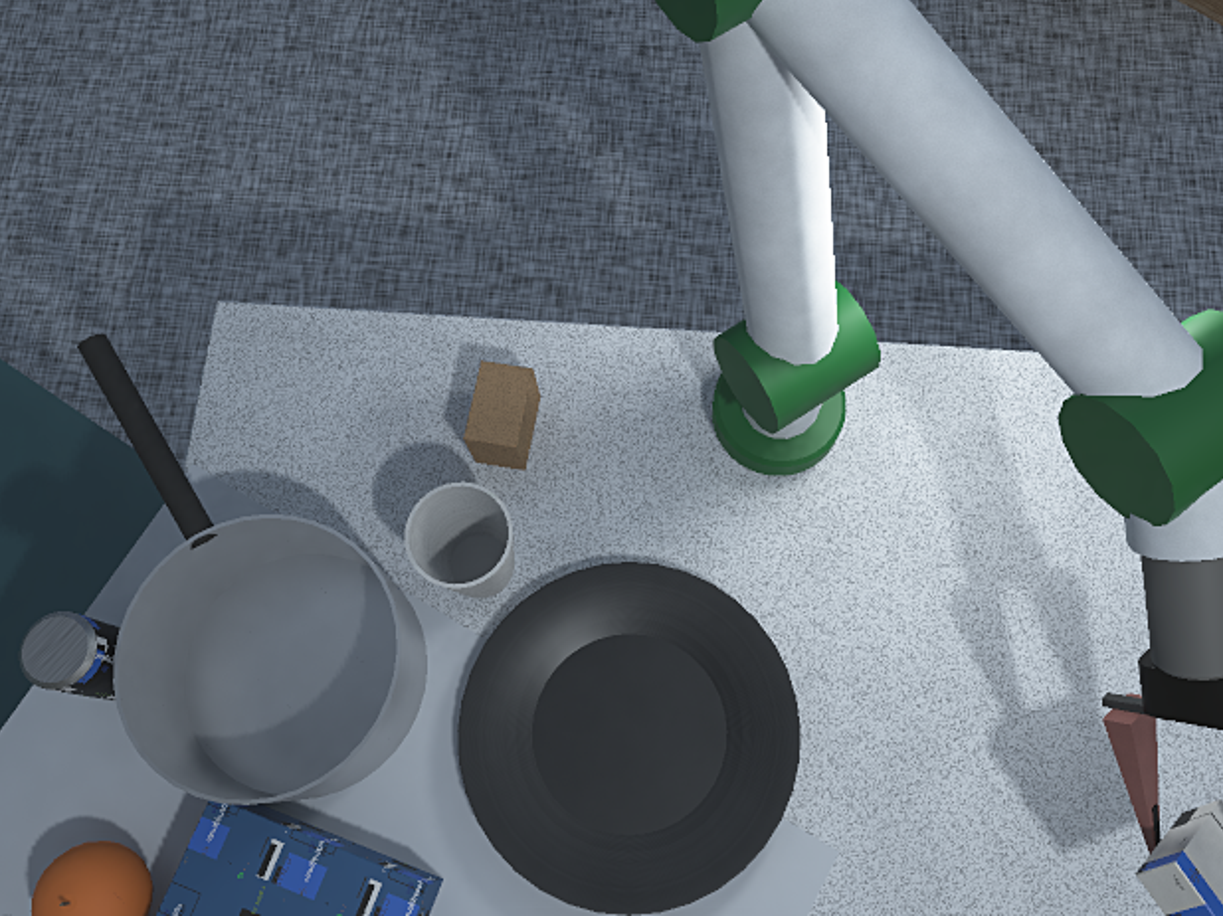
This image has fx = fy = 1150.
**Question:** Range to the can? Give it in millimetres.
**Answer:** 782 mm

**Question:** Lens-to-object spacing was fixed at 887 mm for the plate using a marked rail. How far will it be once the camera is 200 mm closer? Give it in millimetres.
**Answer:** 687 mm

